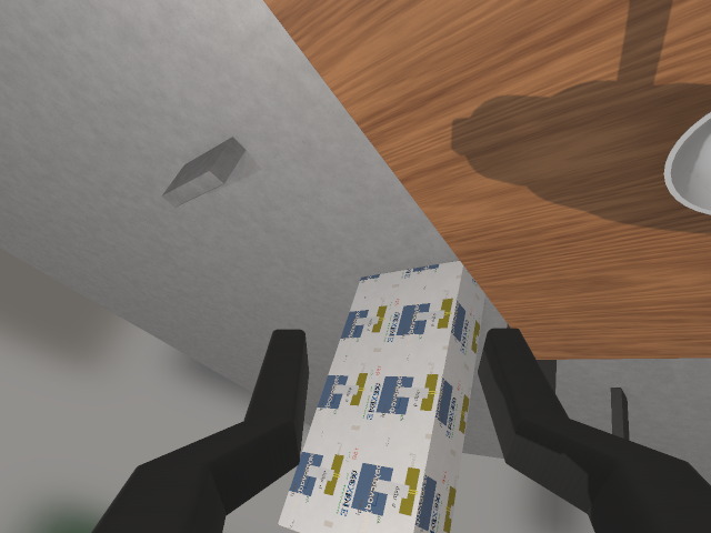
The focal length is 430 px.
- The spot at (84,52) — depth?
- 1.571 metres
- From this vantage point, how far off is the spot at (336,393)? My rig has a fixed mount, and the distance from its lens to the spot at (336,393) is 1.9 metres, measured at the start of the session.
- 1.9 metres
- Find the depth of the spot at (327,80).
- 0.269 metres
